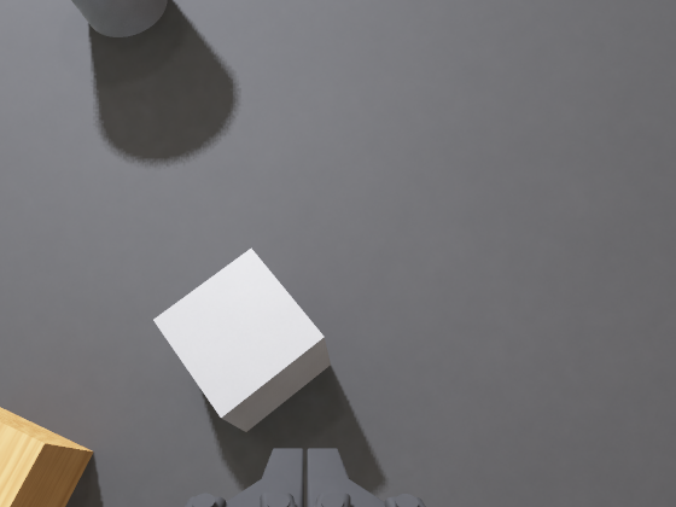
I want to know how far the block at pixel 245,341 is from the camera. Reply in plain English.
Looks like 19.9 cm.
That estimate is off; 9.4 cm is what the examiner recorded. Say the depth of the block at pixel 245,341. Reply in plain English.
Using the given value, 9.4 cm.
